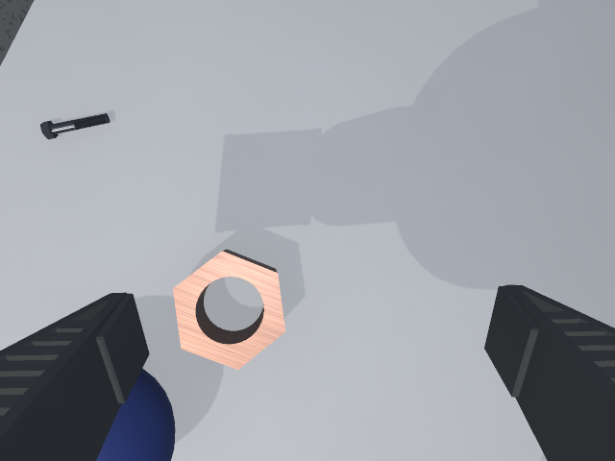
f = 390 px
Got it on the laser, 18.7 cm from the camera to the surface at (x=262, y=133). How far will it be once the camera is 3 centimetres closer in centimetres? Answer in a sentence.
That would be 15.7 centimetres.
